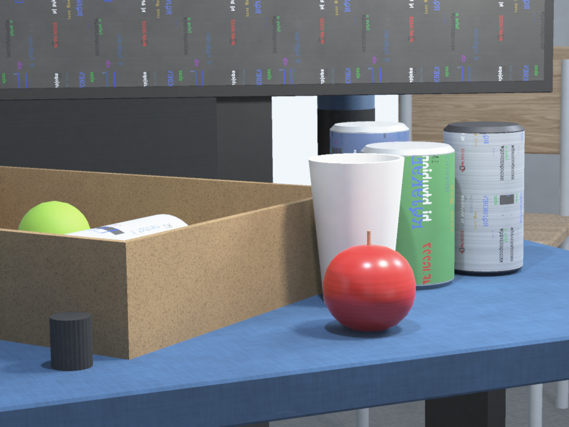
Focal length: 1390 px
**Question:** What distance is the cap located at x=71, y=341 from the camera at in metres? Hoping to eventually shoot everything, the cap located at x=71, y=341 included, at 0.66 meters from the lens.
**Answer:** 0.846

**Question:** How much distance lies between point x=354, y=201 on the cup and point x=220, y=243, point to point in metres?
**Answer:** 0.108

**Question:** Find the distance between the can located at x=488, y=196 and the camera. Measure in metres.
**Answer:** 1.123

